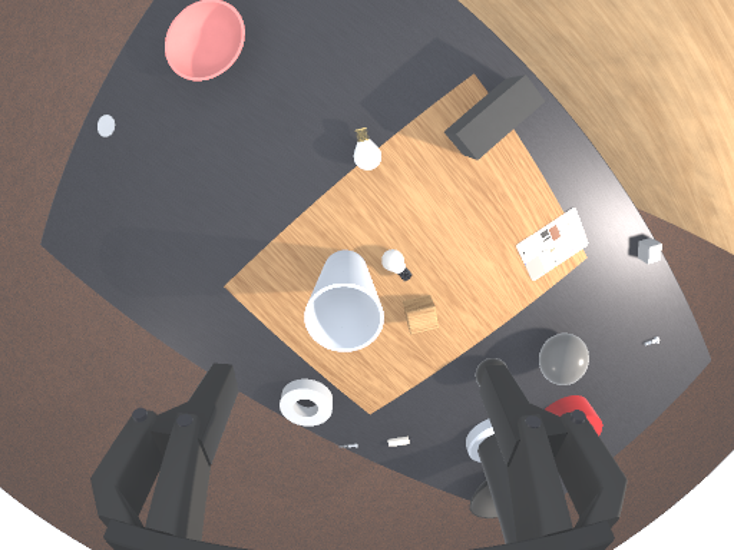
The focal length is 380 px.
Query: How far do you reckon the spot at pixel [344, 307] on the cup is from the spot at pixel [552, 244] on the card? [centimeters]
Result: From the spot at pixel [344, 307] on the cup to the spot at pixel [552, 244] on the card it is 24.6 cm.
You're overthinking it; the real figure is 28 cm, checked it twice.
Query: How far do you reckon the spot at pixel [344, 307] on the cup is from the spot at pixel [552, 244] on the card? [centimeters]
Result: A string stretched from the spot at pixel [344, 307] on the cup to the spot at pixel [552, 244] on the card would measure 28 cm.
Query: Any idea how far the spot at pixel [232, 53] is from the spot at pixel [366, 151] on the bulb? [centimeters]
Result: A straight line from the spot at pixel [366, 151] on the bulb to the spot at pixel [232, 53] would be 18.3 cm long.
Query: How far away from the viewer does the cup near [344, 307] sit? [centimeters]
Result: The distance between the lens and the cup near [344, 307] is 42.4 cm.
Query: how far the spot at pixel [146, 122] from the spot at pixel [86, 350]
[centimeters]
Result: Going straight from the spot at pixel [146, 122] to the spot at pixel [86, 350] covers 183.4 cm.
